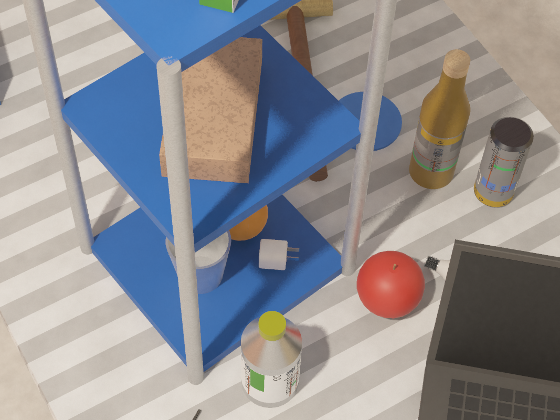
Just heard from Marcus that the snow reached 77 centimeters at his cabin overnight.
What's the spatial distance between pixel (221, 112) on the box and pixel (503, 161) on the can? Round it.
43 centimeters
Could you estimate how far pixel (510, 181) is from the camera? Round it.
150 centimeters
